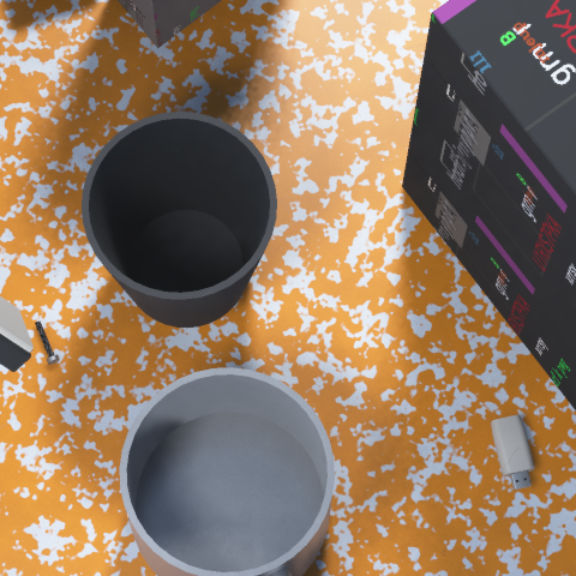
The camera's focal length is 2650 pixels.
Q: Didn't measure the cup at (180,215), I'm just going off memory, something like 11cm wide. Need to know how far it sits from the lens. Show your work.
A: Real size: about 8.2 cm
Opposite edges: (110, 140), (249, 279)
Size in pixels = sqrt((249 - 110)^2 + (279 - 140)^2) = 197 px
Depth = focal length * real size / size in pixels = 2650 * 8.2 / 197 = 110.3 cm
